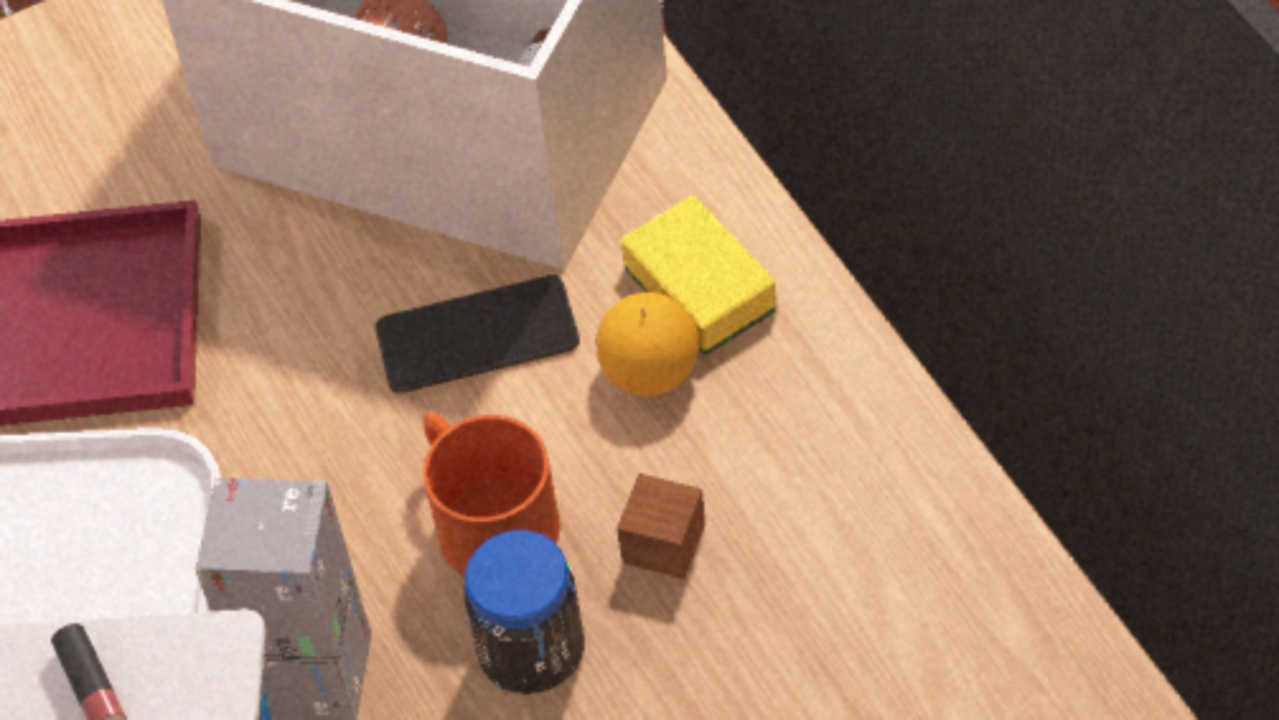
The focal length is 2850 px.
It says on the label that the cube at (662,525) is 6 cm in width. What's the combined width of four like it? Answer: 24 cm
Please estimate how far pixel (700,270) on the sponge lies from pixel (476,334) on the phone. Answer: 19 cm
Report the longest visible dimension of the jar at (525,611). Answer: 12 cm
